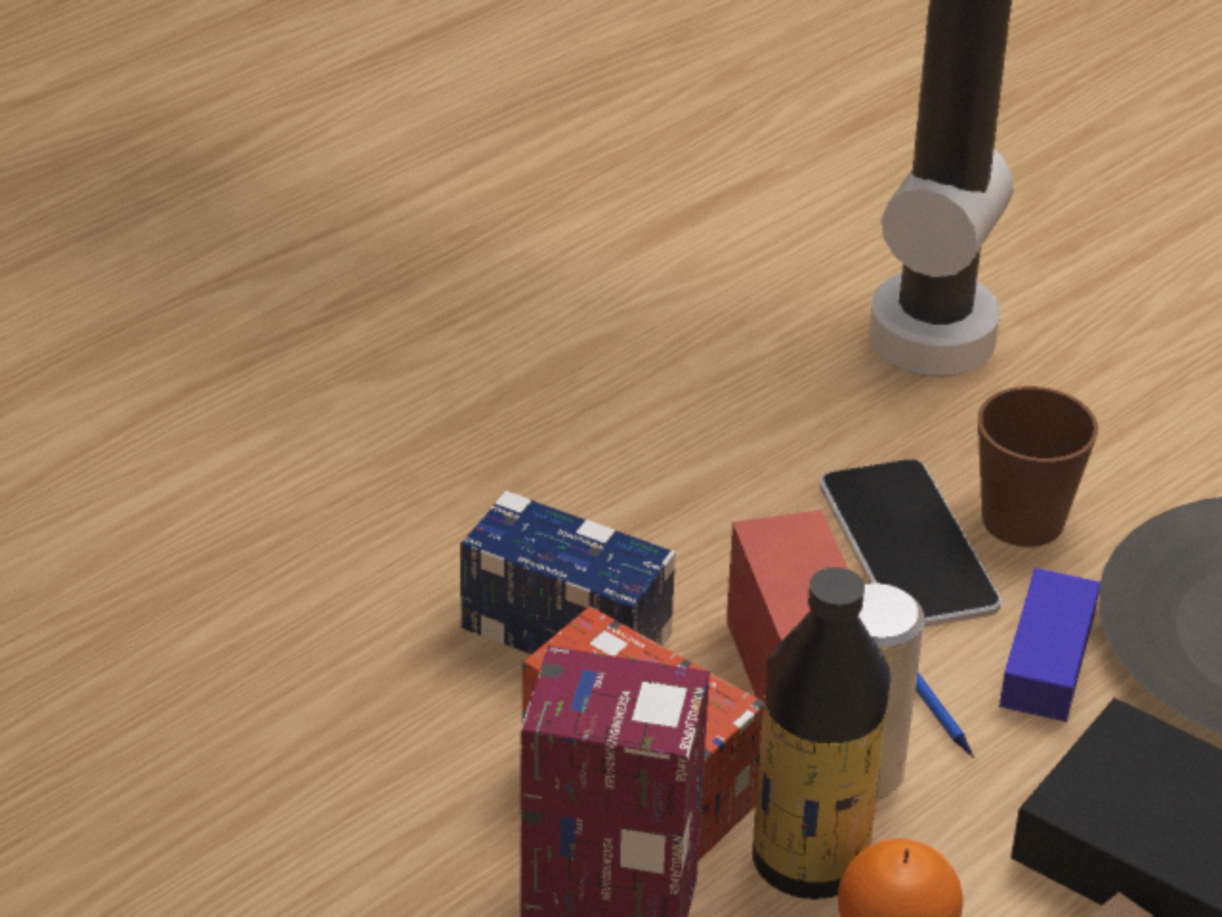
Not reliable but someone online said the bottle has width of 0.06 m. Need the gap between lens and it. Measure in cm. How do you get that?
True size: about 6.7 cm
Edges: (762, 727), (882, 739)
Size in the image = sqrt((882 - 762)^2 + (739 - 727)^2) = 121 px
Focal length: about 2790 px
Depth = focal length * true size / size in the image = 2790 * 6.7 / 121 = 154.5 cm
